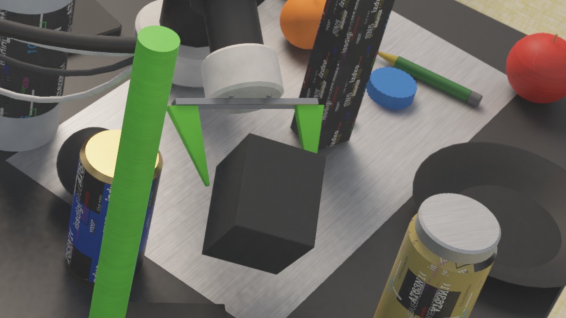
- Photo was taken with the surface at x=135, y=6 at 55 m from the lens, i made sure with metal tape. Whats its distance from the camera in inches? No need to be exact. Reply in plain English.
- I think there's been a mix-up: it looks like 55 inches, not 55 m.
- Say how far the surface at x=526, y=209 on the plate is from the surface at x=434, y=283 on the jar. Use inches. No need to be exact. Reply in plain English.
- roughly 12 inches
